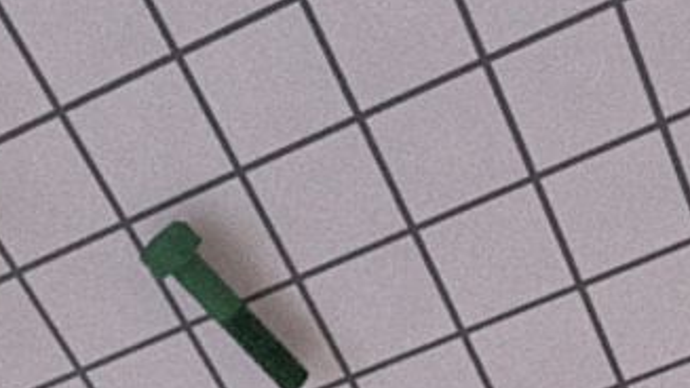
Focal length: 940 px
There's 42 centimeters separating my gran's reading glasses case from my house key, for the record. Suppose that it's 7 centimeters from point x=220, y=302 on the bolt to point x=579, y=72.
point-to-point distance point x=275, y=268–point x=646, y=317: 7 centimeters
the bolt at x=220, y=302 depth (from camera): 16 centimeters
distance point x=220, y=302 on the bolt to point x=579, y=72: 7 centimeters
